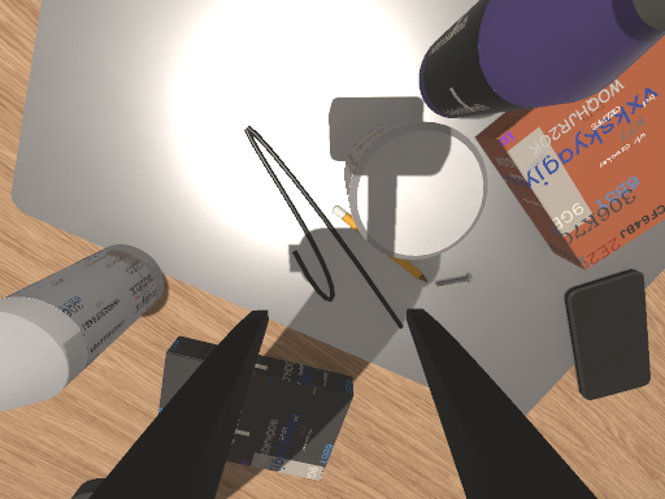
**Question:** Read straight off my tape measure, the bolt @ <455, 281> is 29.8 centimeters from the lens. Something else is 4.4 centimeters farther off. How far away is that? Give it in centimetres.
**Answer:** 34.2

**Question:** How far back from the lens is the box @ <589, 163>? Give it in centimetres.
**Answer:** 22.7

